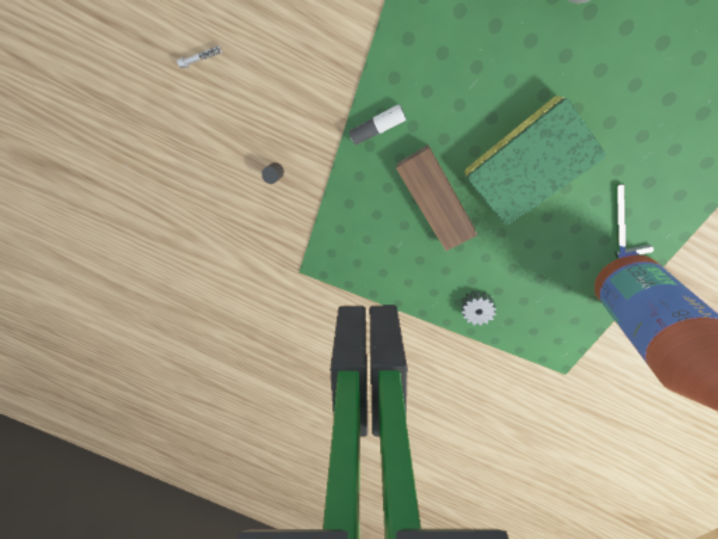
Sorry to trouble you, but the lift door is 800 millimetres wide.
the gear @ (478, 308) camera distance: 400 millimetres
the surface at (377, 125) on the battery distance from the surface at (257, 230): 176 millimetres
